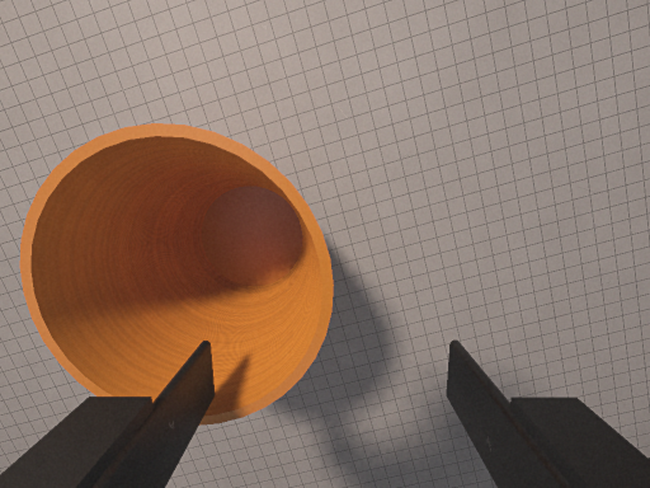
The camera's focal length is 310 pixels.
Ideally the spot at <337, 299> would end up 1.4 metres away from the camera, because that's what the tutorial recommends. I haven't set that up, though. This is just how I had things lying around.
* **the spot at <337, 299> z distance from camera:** 0.17 metres.
